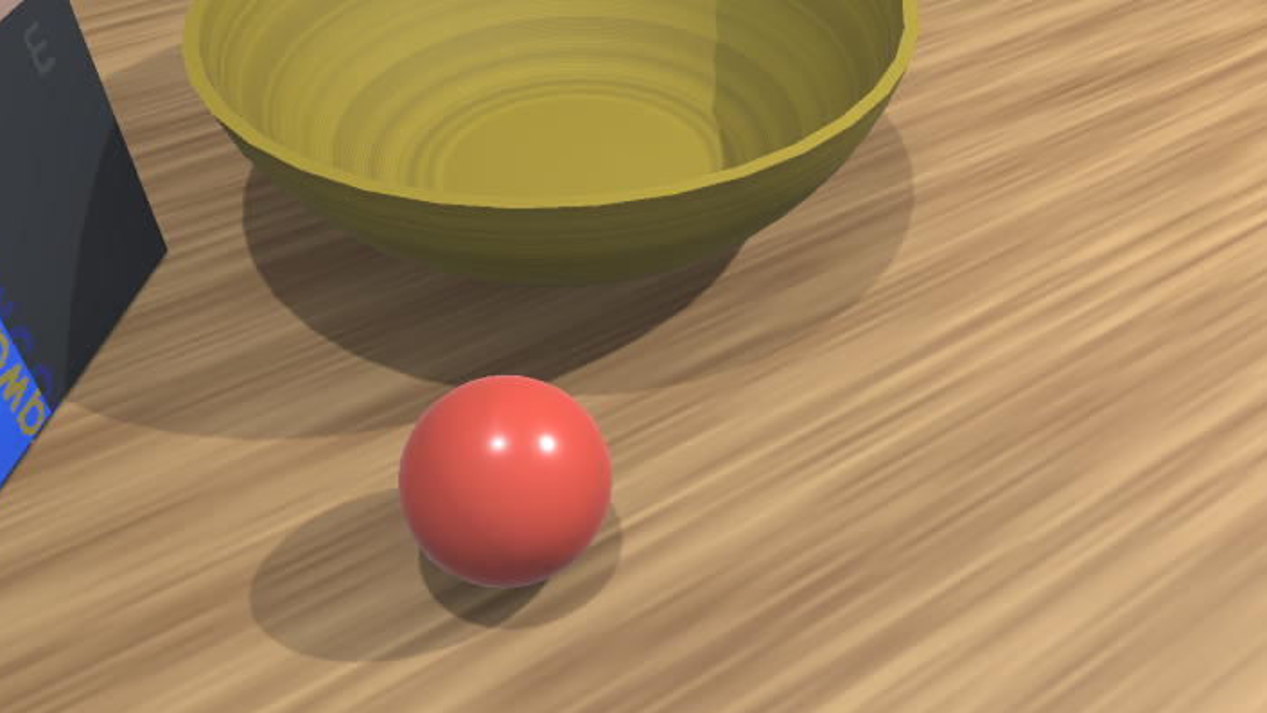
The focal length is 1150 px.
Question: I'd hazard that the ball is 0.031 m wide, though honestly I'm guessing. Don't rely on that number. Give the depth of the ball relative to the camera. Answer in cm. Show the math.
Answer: True span ≈ 3.2 cm
Edges: (399, 481), (611, 481)
Span in pixels = 611 − 399 = 212 px
Depth = focal length × true span ÷ span in pixels = 1150 × 3.2 ÷ 212 = 17.4 cm
